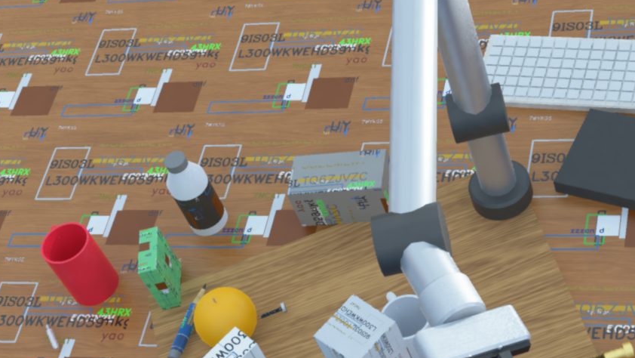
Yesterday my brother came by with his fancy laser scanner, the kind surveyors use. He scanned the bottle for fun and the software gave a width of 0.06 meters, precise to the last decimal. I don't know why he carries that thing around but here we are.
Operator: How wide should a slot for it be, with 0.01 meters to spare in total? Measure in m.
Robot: 0.07 meters.
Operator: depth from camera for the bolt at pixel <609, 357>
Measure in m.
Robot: 1.93 meters.
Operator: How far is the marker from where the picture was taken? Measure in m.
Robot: 2.13 meters.
